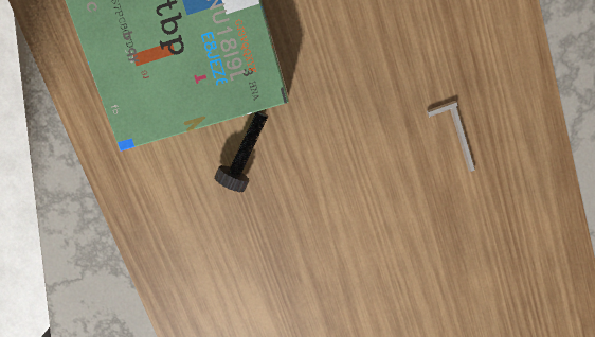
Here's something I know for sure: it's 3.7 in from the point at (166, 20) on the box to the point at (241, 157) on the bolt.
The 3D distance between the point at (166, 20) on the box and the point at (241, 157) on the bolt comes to 3.7 in.
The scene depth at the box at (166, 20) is 10.9 in.
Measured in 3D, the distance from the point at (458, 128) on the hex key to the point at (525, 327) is 6 in.
